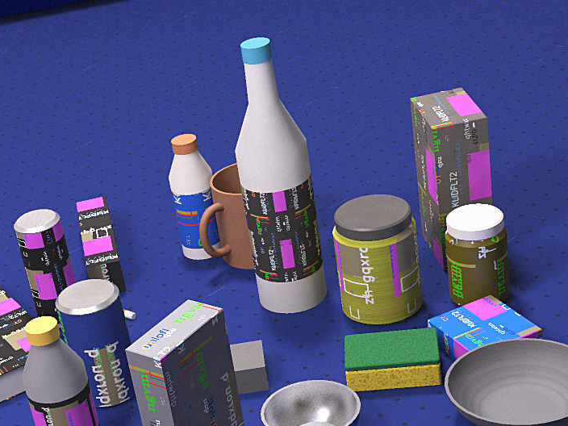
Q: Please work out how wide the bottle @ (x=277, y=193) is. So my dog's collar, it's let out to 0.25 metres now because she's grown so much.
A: 0.07 metres
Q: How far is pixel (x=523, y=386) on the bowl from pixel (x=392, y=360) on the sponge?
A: 0.12 metres
